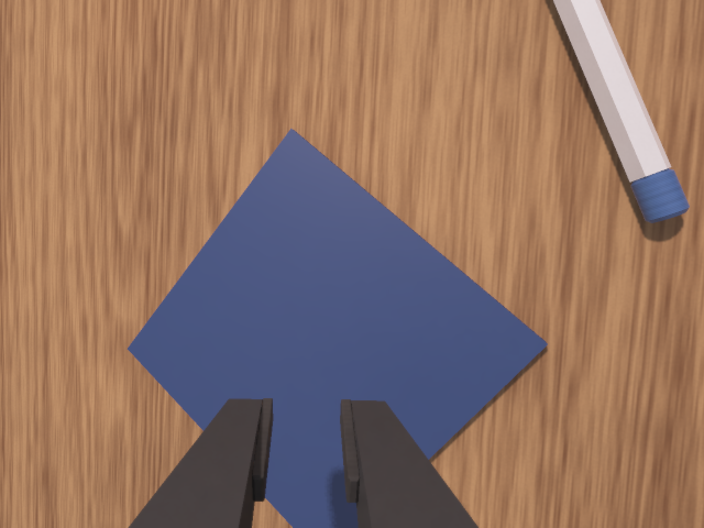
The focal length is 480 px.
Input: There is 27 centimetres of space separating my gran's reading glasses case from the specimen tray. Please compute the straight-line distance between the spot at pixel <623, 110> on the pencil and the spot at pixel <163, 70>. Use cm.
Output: 14
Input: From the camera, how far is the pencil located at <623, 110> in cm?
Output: 13
